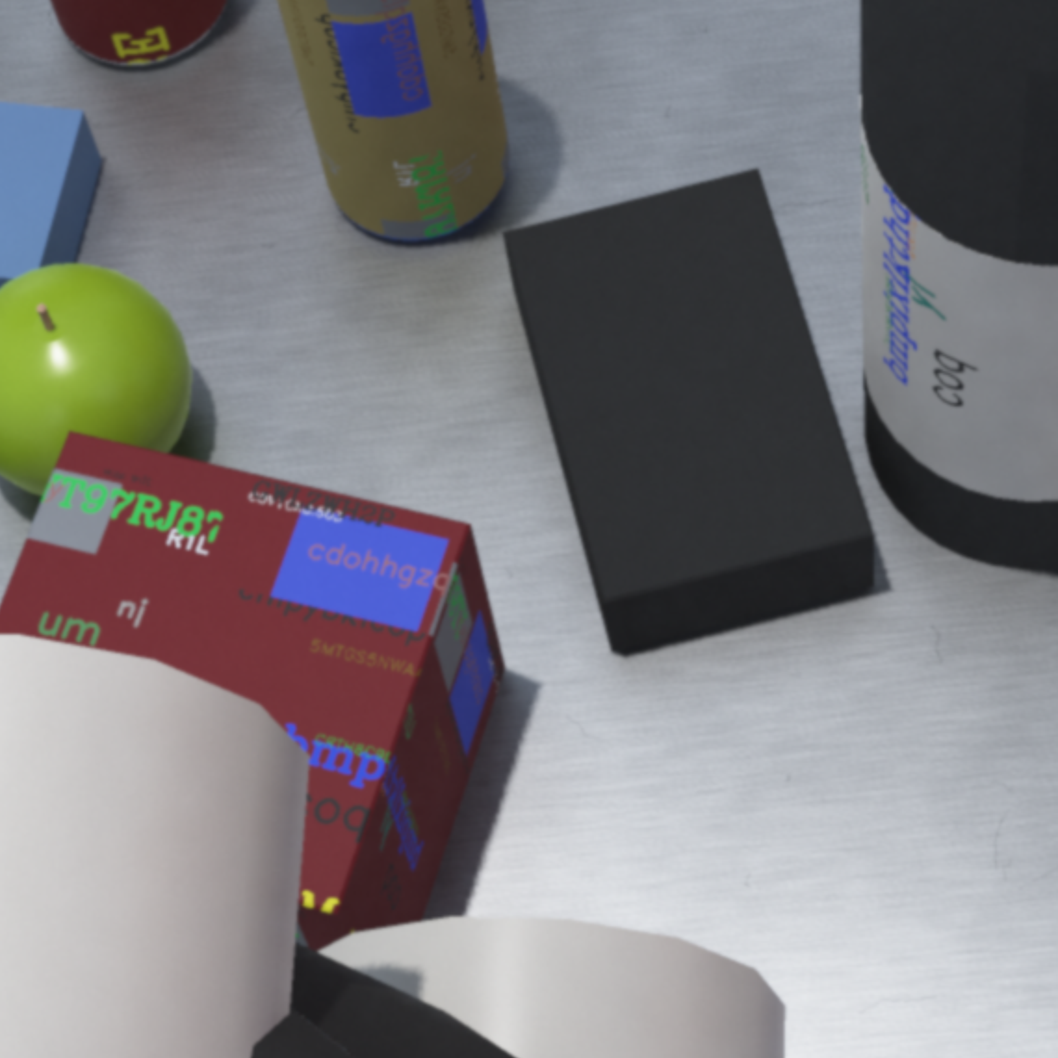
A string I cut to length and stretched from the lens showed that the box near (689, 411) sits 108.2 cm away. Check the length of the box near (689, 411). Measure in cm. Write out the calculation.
Depth ≈ 108.2 cm (given)
Endpoints: (636, 200), (748, 617)
Size in the image = sqrt((748 - 636)^2 + (617 - 200)^2) = 432 px
Focal length ≈ 3410 px
Real size = depth * size in the image / focal length = 108.2 * 432 / 3410 = 13.7 cm
